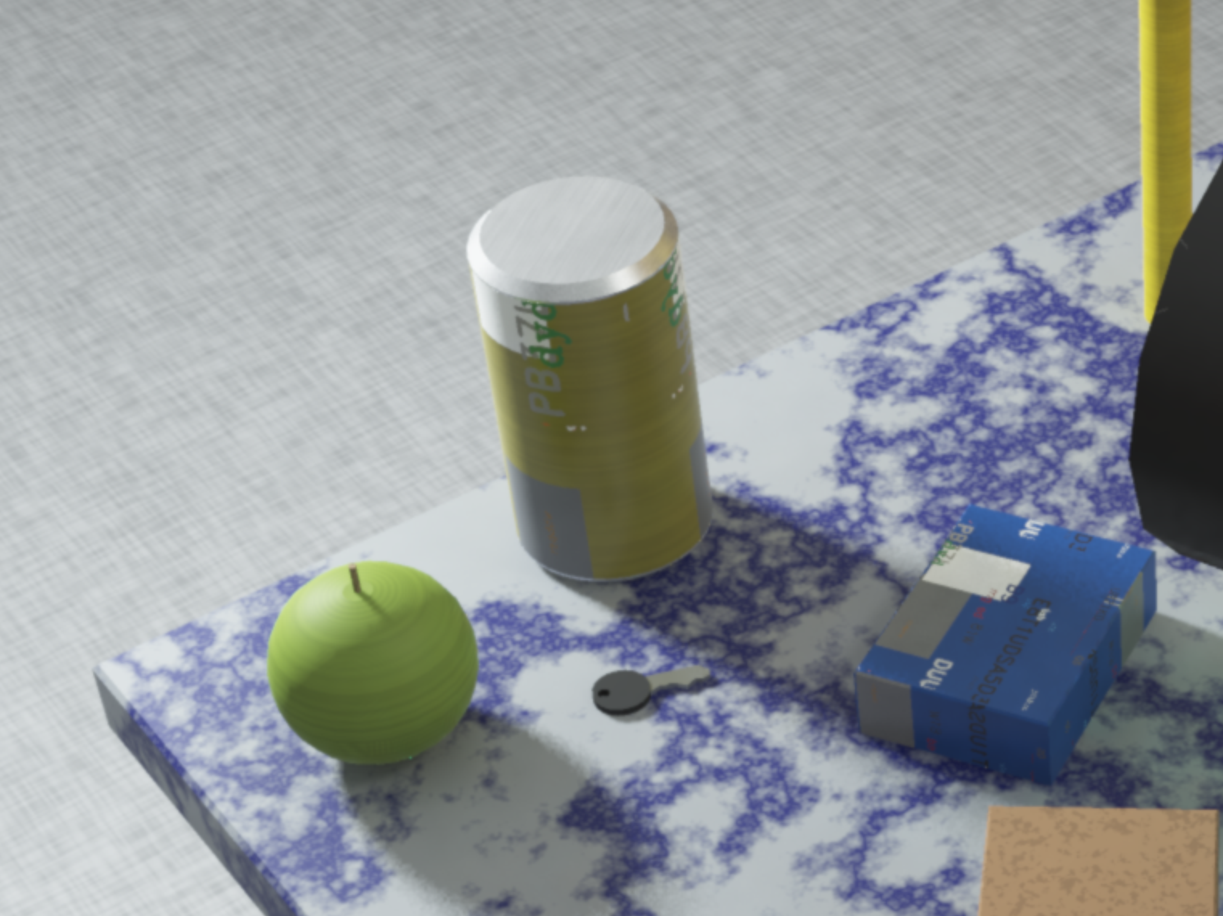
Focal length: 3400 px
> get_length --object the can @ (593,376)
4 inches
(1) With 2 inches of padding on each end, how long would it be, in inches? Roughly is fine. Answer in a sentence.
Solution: It works out to 8 inches.
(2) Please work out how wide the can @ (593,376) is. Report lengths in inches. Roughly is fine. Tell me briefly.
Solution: 2 inches
